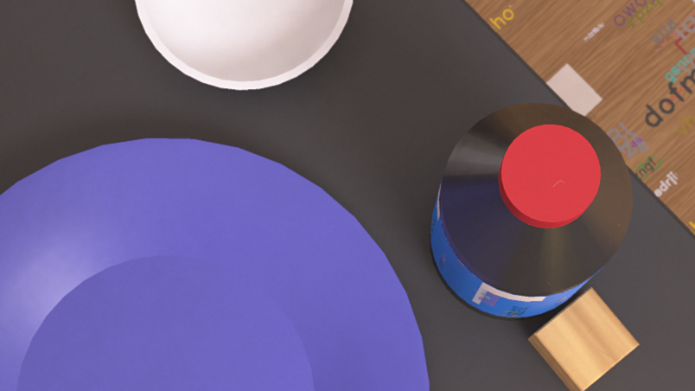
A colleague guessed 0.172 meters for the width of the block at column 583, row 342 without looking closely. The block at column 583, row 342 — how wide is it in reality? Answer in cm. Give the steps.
Depth ≈ 69.2 cm
Edge pixels: (551, 368), (614, 315)
Size in pixels = √((614 − 551)² + (368 − 315)²) = 82 px
Focal length ≈ 1900 px
Actual size = depth × size in pixels ÷ focal length = 69.2 × 82 ÷ 1900 = 3.0 cm
